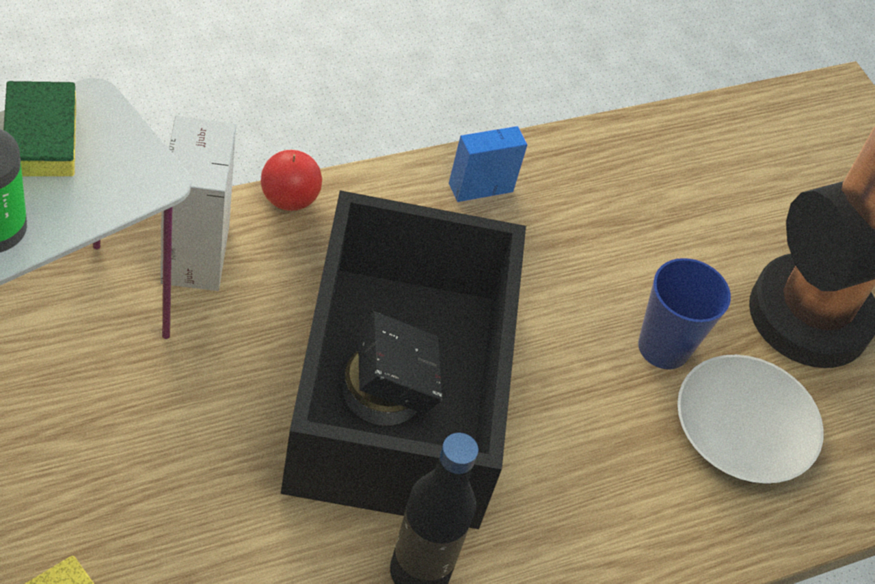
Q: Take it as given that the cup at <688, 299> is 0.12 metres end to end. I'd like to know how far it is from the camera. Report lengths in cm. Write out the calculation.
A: Real size ≈ 12.0 cm, as given
Endpoints: (641, 354), (710, 266)
Size in the image = √((710 − 641)² + (354 − 266)²) = 112 px
Focal length ≈ 1450 px
Depth = focal length × real size ÷ size in the image = 1450 × 12.0 ÷ 112 = 155.4 cm
